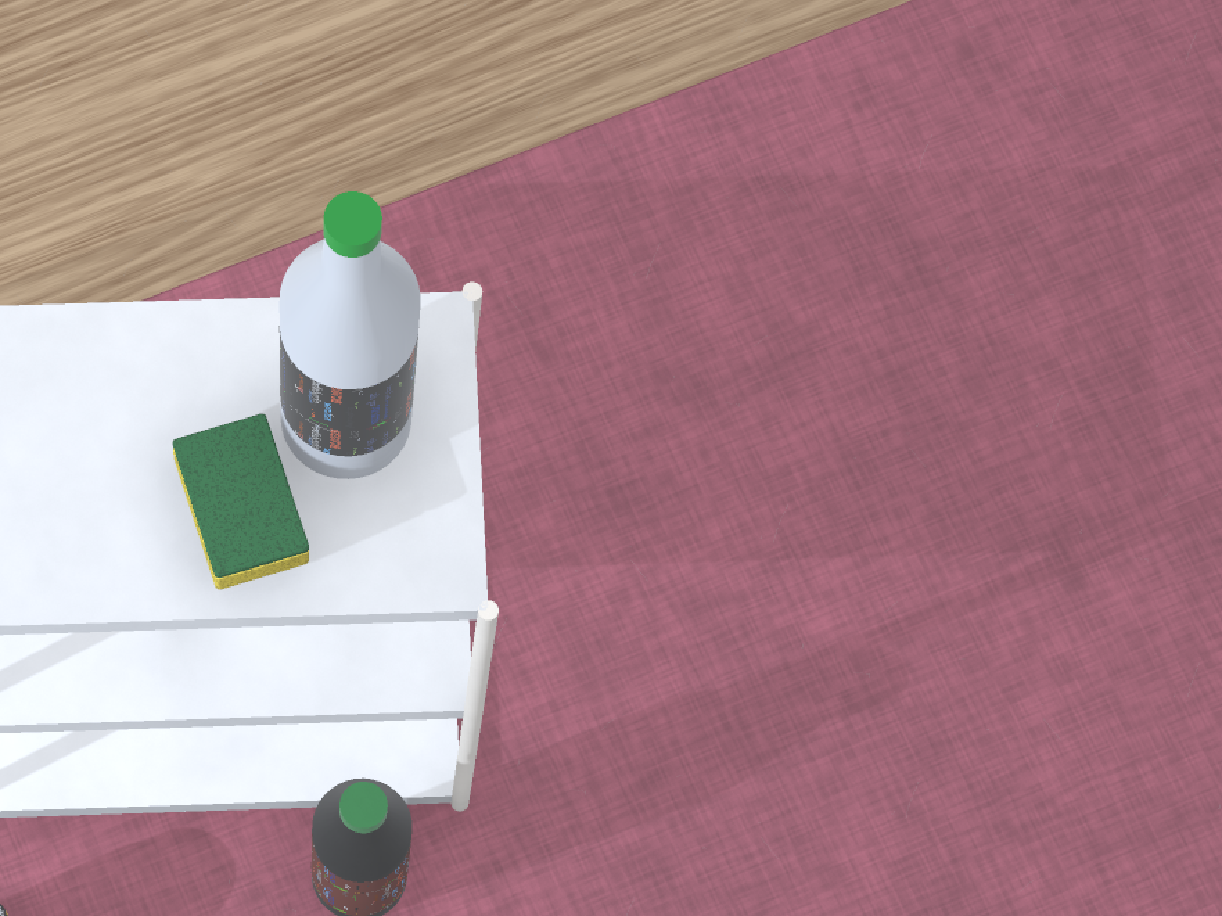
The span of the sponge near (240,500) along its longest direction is 9 cm.
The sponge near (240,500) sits 239 cm from the camera.
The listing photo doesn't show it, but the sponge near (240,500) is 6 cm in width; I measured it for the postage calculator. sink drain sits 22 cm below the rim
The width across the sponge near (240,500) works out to 6 cm.
